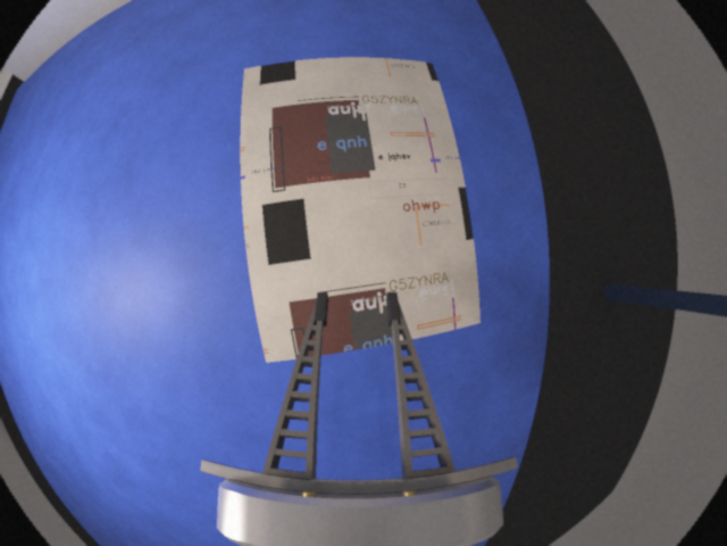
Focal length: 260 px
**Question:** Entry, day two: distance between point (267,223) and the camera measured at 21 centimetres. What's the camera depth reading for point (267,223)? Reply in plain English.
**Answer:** Point (267,223) sits 21 centimetres from the camera.

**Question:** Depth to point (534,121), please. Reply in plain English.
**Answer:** Point (534,121) has a depth from the camera of 104.5 centimetres.

